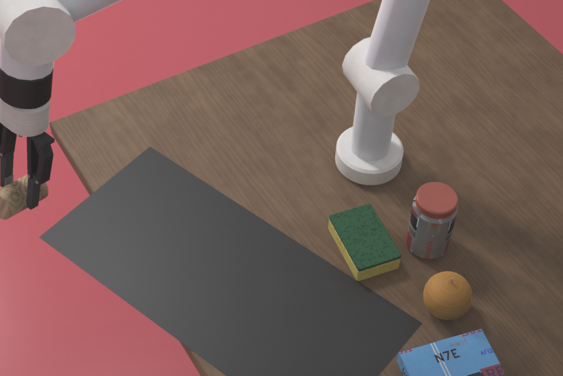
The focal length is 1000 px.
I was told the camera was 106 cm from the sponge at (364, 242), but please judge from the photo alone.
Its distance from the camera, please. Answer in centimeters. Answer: 144.4
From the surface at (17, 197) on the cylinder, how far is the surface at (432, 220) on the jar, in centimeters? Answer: 56.3
